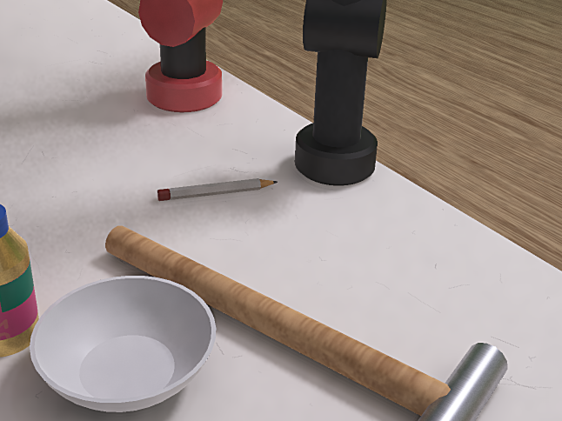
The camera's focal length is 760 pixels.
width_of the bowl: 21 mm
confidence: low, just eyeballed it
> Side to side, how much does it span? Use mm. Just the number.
118
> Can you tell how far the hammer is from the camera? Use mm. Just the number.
503
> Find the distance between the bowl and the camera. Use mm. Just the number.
536
